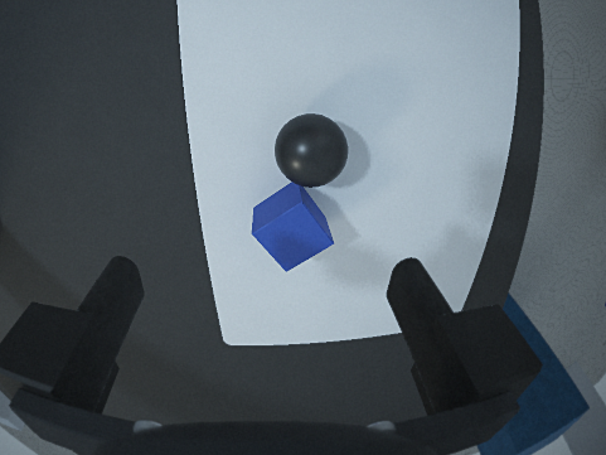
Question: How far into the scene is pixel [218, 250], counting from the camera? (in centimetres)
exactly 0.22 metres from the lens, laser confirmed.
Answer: The depth is 22 cm.

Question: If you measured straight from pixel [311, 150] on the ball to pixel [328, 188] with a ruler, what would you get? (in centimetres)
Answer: I get 5.7 cm.

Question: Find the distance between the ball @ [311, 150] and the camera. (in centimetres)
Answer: It's 14.9 cm away.

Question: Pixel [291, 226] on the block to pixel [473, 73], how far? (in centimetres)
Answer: 15.7 cm

